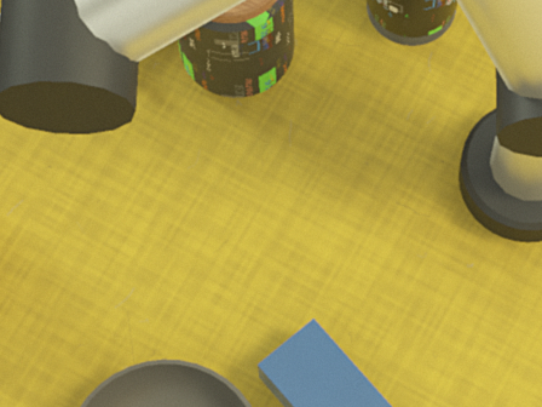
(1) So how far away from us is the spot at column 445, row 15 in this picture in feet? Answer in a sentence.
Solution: The scene depth at the spot at column 445, row 15 is 4.5 ft.
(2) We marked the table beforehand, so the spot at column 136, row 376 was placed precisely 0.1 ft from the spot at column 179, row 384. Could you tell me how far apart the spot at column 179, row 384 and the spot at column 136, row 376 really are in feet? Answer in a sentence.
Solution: A string stretched from the spot at column 179, row 384 to the spot at column 136, row 376 would measure 0.1 ft.
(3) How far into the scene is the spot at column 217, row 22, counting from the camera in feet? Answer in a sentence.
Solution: The depth of the spot at column 217, row 22 is 4.3 ft.
